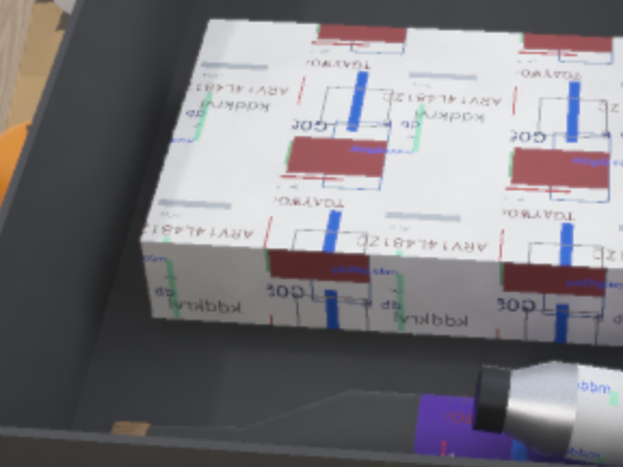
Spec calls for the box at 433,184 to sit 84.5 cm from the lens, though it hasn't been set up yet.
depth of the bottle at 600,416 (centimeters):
74.7
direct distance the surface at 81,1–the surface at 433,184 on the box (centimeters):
21
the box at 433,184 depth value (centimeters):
93.1
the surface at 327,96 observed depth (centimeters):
99.4
